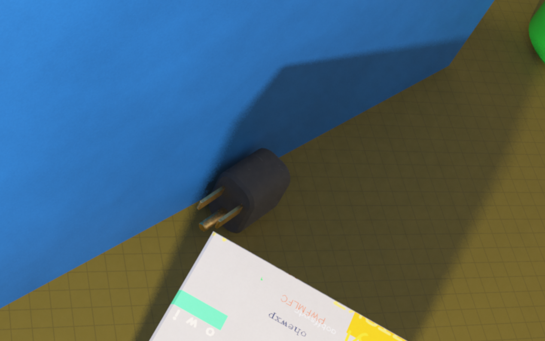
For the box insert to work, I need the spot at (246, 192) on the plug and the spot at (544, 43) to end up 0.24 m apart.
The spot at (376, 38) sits 0.512 m from the camera.
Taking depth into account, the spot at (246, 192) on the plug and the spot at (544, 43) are 0.273 m apart.
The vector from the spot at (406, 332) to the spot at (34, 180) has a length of 0.221 m.
